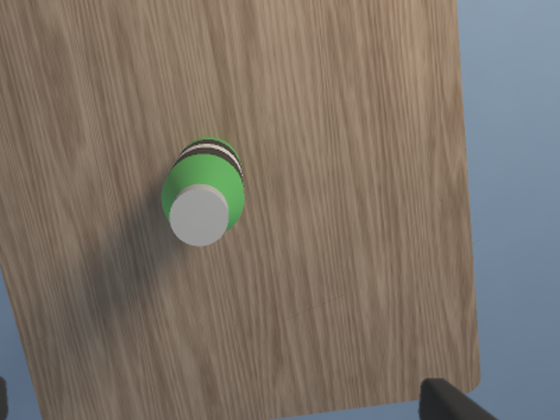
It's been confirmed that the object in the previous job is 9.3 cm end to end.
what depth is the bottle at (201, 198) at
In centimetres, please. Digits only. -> 26.8
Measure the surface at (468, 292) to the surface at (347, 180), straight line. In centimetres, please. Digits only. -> 13.4
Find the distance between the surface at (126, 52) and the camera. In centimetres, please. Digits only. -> 37.5
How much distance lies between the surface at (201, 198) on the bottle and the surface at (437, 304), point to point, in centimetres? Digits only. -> 25.4
